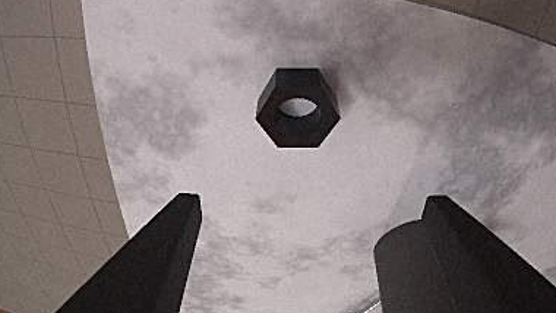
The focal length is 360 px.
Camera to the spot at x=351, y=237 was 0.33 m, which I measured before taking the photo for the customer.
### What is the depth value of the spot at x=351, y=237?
0.33 m

